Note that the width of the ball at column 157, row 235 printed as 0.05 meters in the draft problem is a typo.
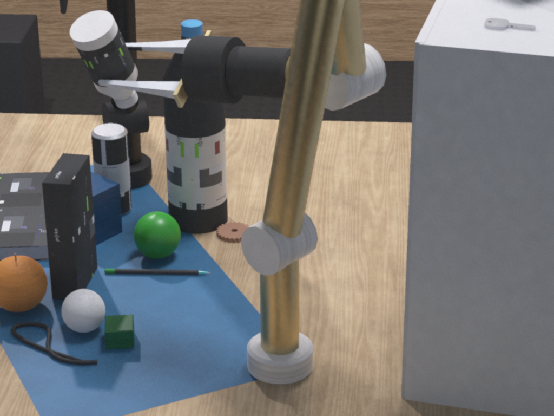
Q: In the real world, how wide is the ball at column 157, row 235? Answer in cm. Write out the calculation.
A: Distance: about 211.5 cm
Edge pixels: (140, 251), (173, 218)
Size in the image = sqrt((173 - 140)^2 + (251 - 218)^2) = 47 px
Focal length: about 1500 px
True size = distance * size in the image / focal length = 211.5 * 47 / 1500 = 6.6 cm
